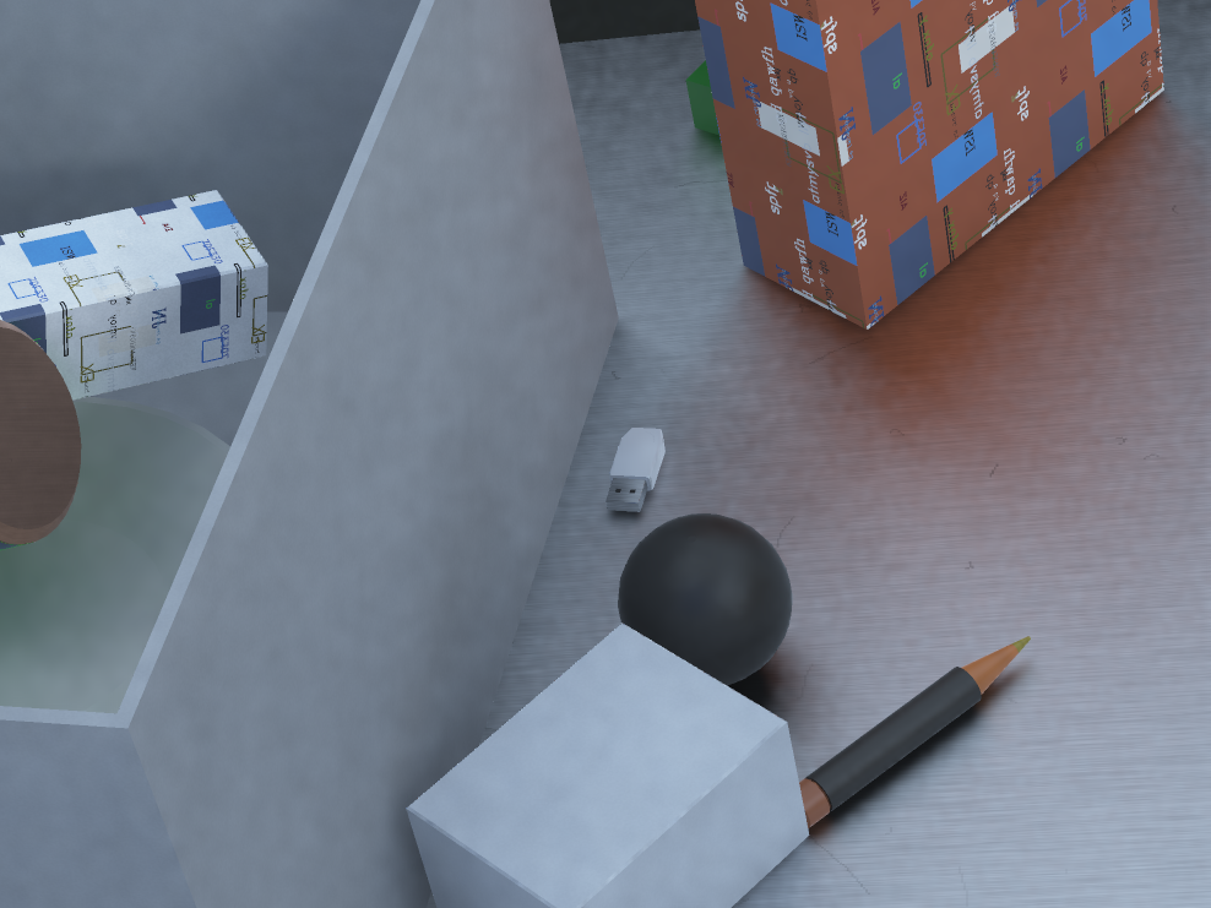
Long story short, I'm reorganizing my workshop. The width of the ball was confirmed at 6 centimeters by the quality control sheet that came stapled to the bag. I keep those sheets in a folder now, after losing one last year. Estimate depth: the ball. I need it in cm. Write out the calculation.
Real size = 6.0 cm (your figure)
Edges: (637, 545), (784, 633)
Apparent size = √((784 − 637)² + (633 − 545)²) = 171 px
Focal length ≈ 3460 px
Distance from the camera = focal length × real size / apparent size = 3460 × 6.0 / 171 = 121.4 cm
